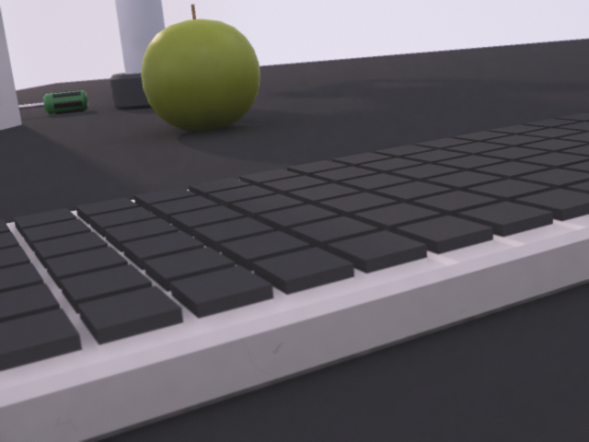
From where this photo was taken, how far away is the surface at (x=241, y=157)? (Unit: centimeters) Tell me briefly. 40.5 centimetres.
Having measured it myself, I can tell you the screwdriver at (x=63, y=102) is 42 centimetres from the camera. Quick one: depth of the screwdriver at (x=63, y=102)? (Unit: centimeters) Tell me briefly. Depth: 42 centimetres.
